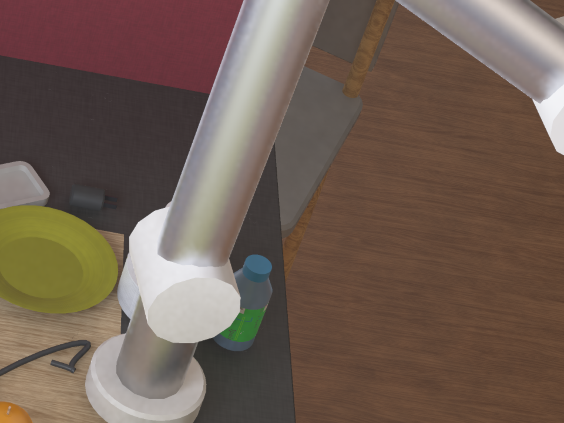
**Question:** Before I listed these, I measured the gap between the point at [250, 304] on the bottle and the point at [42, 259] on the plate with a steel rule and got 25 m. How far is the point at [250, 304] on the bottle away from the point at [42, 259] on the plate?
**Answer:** That 25 m doesn't fit this picture. I'd estimate 25 cm.

